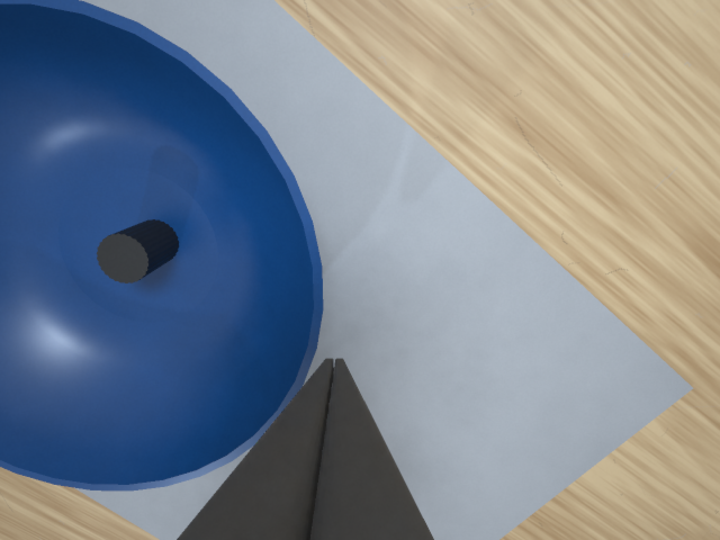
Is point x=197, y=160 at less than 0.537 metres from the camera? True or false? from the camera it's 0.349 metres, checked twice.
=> true
